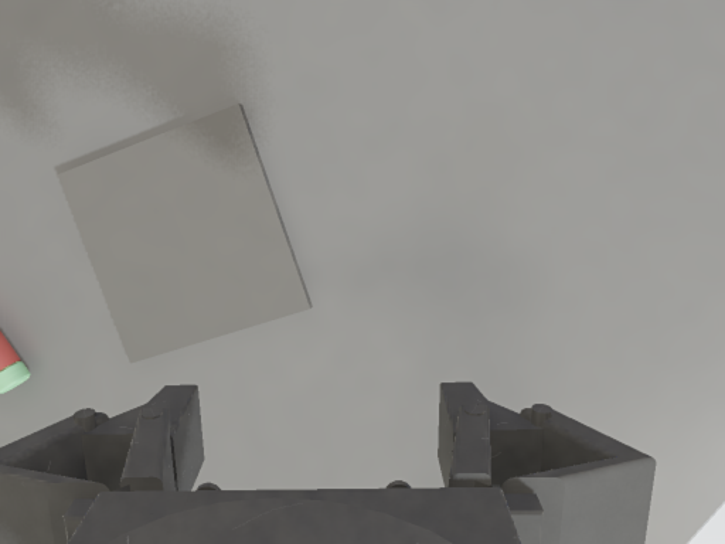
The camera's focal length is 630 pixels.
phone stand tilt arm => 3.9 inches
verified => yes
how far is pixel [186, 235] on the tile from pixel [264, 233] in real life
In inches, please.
1.4

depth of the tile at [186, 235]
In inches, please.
10.8

